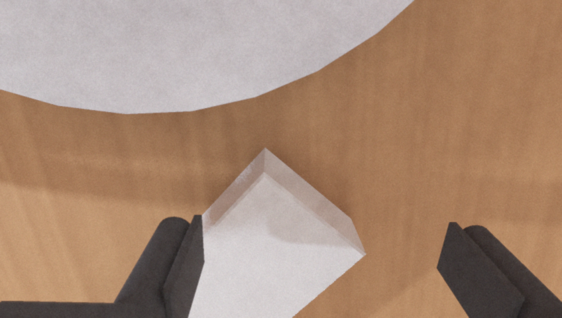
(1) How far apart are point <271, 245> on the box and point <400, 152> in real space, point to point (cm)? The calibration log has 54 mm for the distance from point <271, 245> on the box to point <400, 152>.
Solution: 5.4 cm
